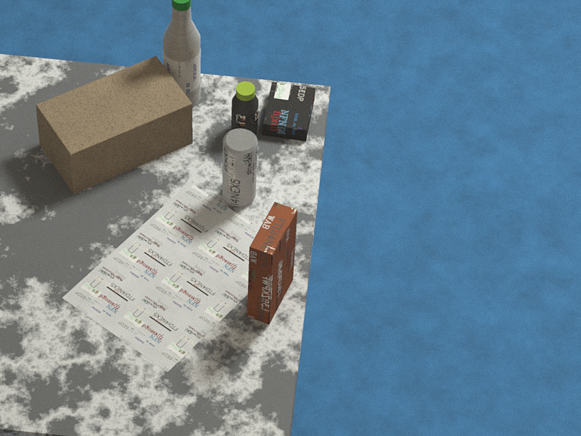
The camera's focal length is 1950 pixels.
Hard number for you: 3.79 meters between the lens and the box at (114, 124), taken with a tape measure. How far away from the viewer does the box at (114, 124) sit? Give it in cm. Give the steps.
Depth ≈ 379.0 cm (from the question)
Answer: 379.0 cm
